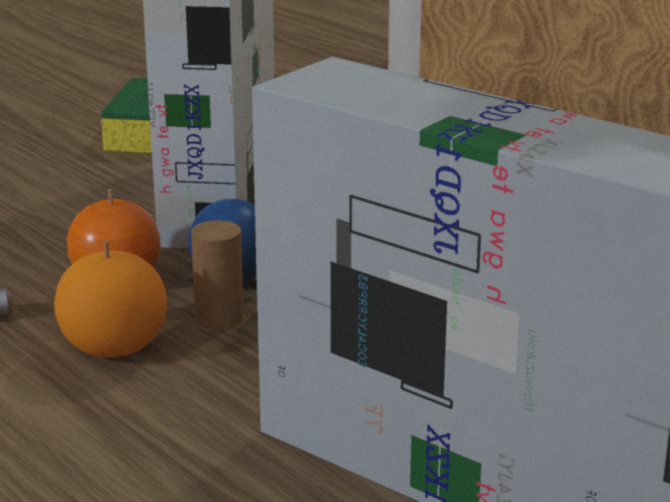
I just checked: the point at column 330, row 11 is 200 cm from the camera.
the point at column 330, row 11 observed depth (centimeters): 200
